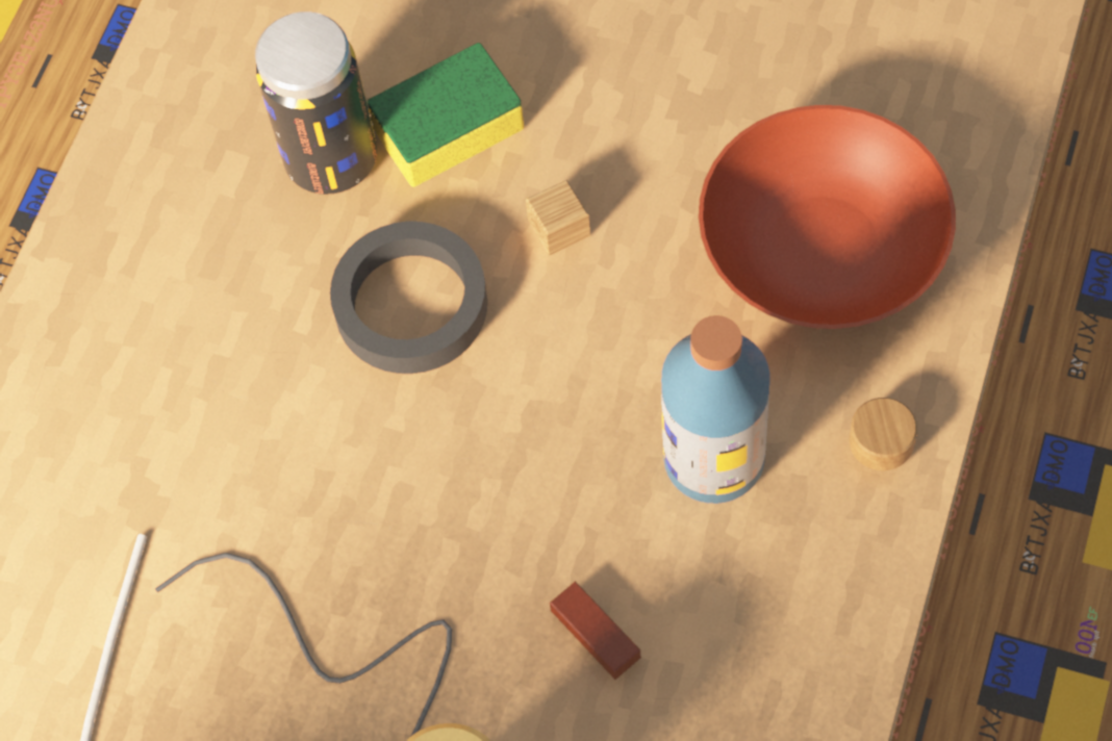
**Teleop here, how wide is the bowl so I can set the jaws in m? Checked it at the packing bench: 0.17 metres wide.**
0.17 metres

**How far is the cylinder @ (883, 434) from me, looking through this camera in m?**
1.5 metres

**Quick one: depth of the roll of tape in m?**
1.58 metres

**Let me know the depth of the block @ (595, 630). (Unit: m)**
1.45 metres

